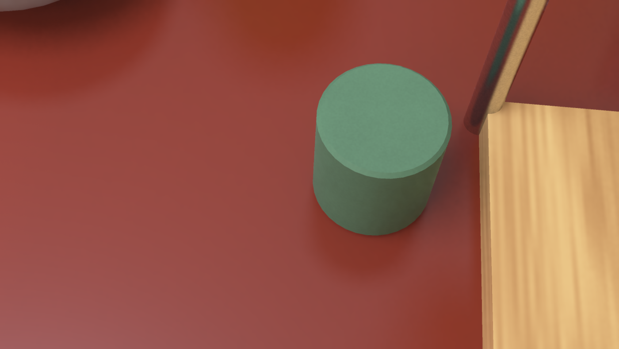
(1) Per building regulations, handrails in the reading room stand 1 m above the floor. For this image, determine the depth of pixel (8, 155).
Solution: 0.257 m
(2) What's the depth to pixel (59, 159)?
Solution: 0.257 m
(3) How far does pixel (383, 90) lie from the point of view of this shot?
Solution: 0.224 m
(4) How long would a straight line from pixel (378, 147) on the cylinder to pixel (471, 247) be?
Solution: 0.054 m
